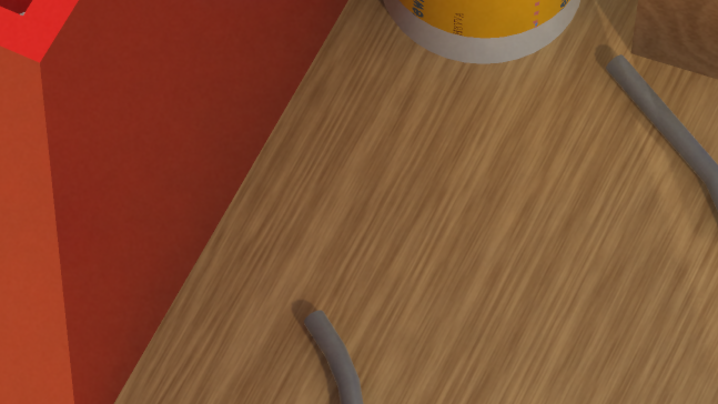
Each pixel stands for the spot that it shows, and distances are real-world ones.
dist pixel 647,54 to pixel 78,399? I'd say 22.1 cm.
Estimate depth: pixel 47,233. Around 107.1 cm.
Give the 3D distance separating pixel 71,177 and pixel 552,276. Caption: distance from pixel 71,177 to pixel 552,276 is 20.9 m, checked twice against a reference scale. Roughly 20.9 cm. The 20.9 m figure must have the wrong number or unit.
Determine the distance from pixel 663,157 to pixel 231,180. I get 13.3 cm.
